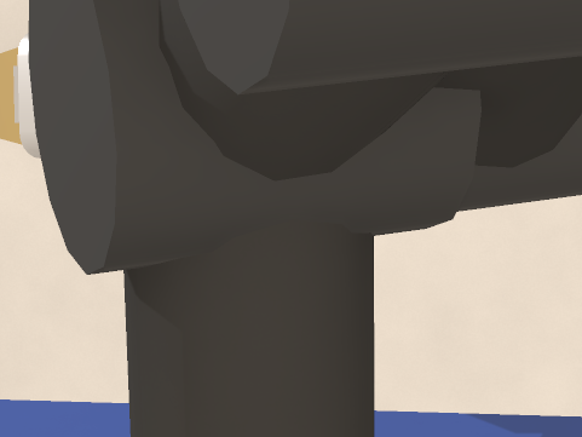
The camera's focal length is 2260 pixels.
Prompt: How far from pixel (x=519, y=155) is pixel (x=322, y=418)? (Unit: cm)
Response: 15.5 cm.

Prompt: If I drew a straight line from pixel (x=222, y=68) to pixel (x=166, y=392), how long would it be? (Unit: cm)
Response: 14.1 cm.

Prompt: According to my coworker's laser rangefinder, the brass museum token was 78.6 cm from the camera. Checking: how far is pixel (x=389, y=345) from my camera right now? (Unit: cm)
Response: 92.8 cm.

